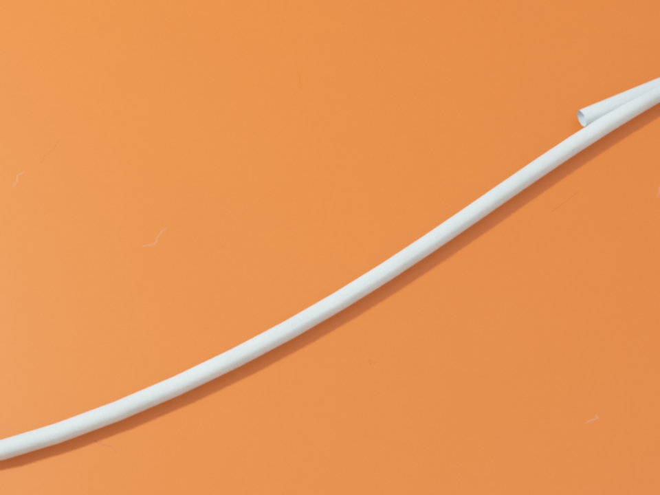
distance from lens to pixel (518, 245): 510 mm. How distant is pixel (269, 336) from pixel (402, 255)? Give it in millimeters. 58 mm.
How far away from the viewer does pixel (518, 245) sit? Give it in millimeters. 510 mm.
